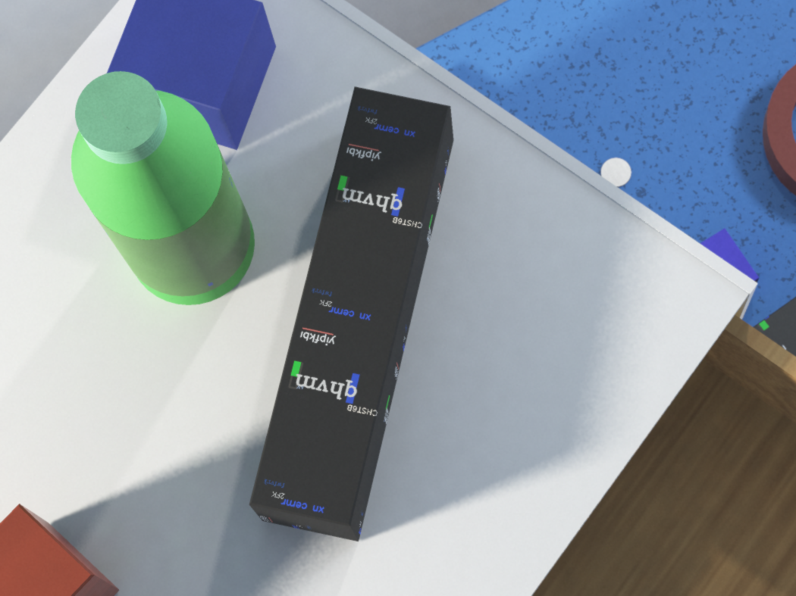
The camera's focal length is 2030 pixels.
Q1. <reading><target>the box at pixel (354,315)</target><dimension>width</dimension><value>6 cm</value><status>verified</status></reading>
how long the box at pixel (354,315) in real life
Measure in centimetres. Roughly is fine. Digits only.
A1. 23

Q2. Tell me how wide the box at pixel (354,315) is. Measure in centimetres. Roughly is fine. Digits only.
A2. 6

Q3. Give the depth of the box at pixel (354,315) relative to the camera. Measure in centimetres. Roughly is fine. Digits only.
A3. 103

